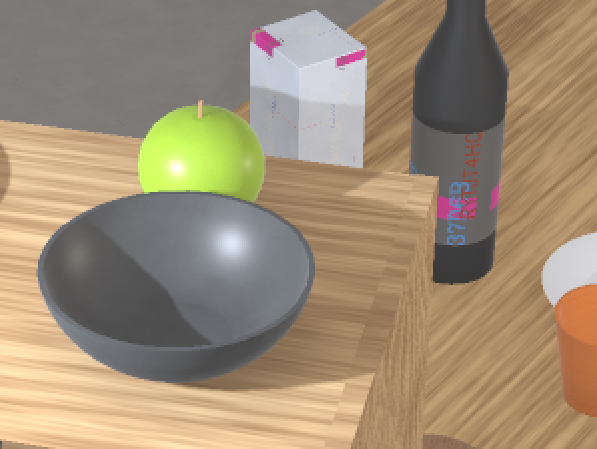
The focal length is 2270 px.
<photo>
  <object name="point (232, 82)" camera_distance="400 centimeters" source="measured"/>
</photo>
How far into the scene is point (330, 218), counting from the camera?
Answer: 130 centimeters
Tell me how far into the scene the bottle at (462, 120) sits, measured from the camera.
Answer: 183 centimeters
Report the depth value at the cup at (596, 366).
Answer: 174 centimeters
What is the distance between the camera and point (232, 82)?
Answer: 400 centimeters
